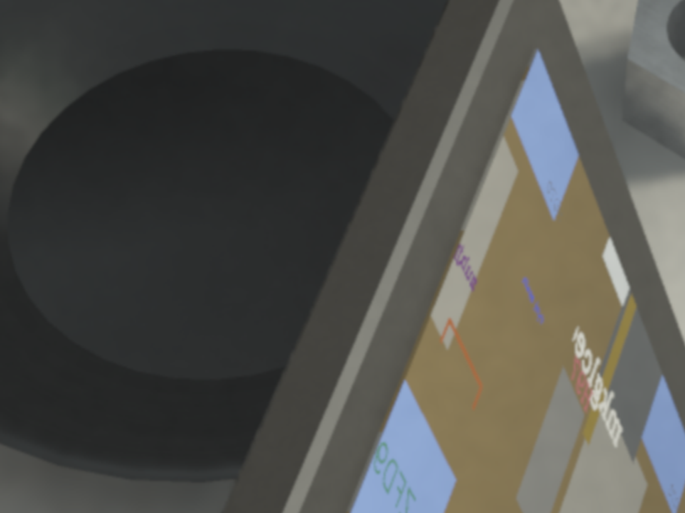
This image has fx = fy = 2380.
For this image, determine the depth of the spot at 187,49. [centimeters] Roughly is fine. 52 cm
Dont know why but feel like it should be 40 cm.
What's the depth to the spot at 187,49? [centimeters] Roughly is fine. 52 cm
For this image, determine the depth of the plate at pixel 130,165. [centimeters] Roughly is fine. 50 cm
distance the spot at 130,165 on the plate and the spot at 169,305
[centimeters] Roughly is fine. 4 cm
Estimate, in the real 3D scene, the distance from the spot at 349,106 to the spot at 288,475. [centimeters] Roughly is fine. 29 cm
